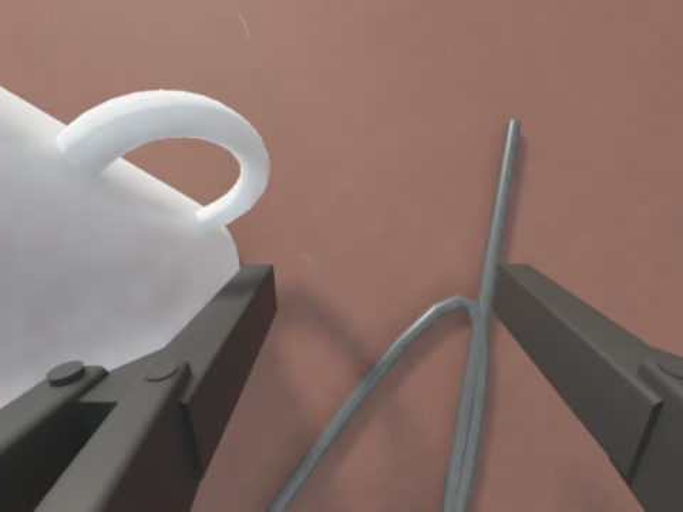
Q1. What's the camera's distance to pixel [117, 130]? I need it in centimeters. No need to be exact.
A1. 7 centimetres.

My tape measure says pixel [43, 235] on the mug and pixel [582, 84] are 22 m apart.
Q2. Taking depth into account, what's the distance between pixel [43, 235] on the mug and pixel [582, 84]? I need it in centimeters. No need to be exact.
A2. It looks closer to 22 centimetres, so I'd double-check that 22 m.

